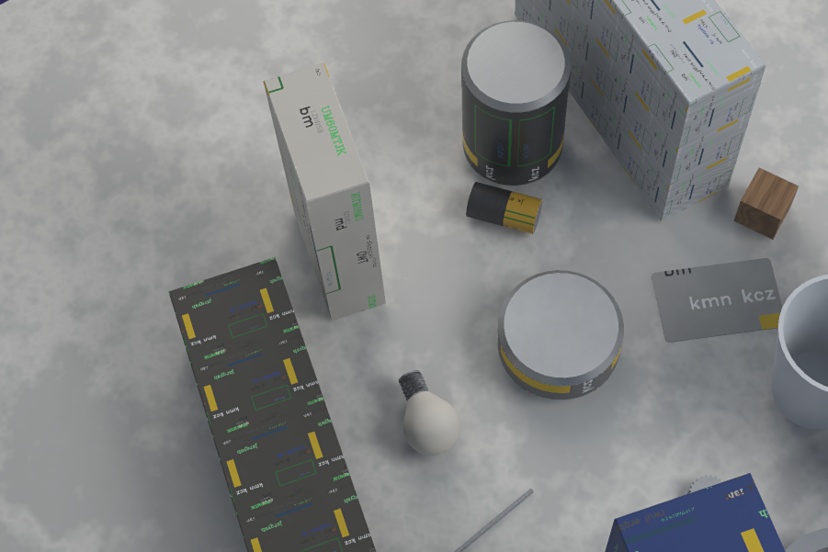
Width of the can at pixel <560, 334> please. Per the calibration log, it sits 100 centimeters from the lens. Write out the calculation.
Depth ~ 100.0 cm (your figure)
Edges: (498, 331), (622, 338)
Apparent span = sqrt((622 - 498)**2 + (338 - 331)**2) = 124 px
Focal length ~ 1490 px
Actual span = depth * apparent span / focal length = 100.0 * 124 / 1490 = 8.3 cm
